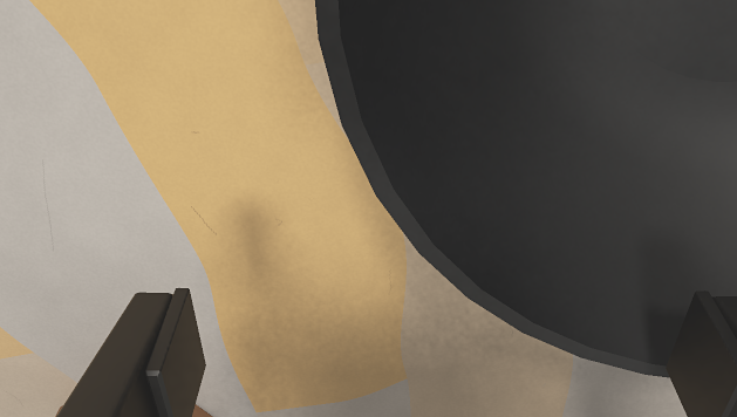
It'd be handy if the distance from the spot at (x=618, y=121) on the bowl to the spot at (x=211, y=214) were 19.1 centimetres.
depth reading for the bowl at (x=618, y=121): 13.1 centimetres
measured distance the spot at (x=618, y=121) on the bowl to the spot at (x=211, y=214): 9.4 centimetres
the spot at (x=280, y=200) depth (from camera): 15.5 centimetres
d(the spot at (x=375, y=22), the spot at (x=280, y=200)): 6.9 centimetres
